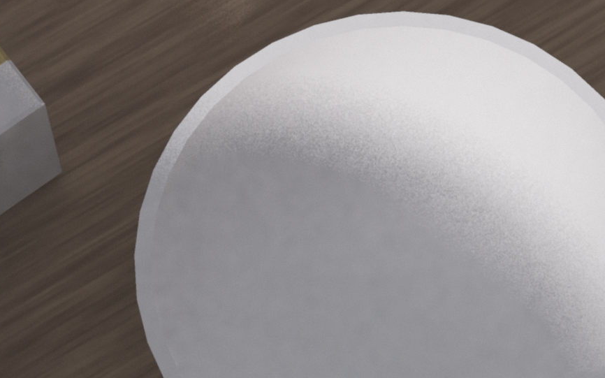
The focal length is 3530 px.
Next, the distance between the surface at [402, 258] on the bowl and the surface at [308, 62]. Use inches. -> approx. 1.7 inches
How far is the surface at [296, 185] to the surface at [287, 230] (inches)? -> approx. 0.3 inches
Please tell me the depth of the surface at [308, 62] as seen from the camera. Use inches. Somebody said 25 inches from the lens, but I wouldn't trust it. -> approx. 26.4 inches
